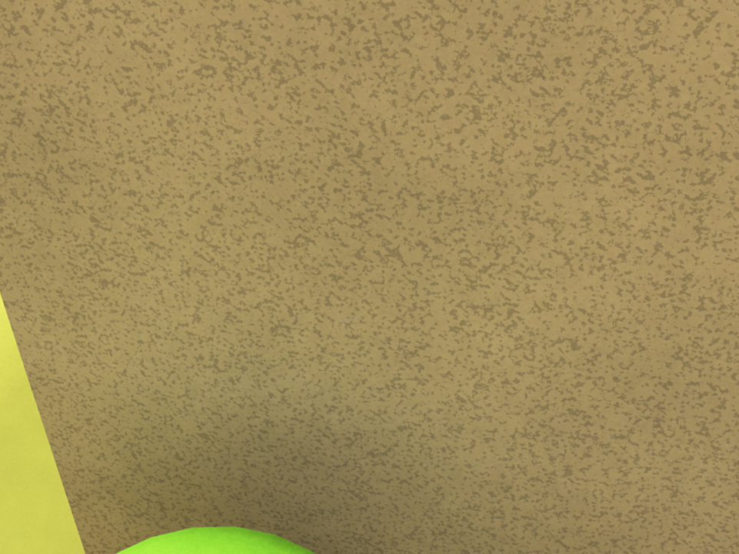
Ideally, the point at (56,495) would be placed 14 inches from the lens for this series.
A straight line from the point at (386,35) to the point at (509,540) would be 5 inches long.
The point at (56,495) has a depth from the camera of 12 inches.
